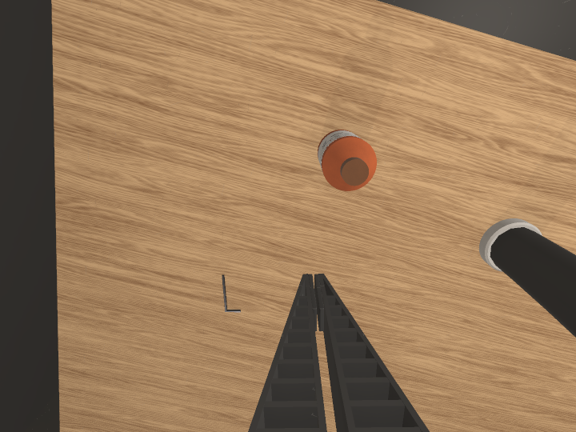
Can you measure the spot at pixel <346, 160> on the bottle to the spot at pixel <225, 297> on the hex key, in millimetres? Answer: 352 mm
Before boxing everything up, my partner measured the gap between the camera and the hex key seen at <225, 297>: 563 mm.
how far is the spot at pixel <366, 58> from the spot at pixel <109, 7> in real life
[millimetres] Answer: 348 mm
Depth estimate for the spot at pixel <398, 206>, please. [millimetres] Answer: 496 mm
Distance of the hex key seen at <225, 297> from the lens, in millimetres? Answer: 563 mm
